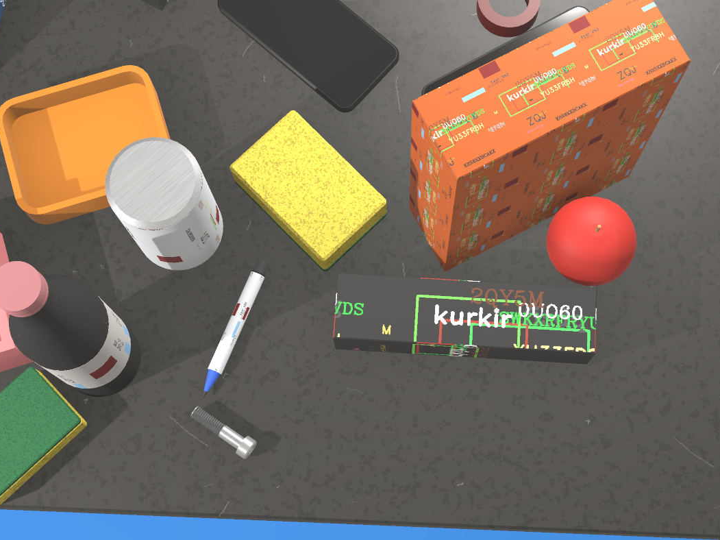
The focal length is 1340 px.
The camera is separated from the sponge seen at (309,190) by 1m.
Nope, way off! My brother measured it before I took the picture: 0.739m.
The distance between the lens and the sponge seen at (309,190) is 0.739m.
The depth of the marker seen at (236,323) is 0.74m.
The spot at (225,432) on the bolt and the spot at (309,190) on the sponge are 0.14m apart.
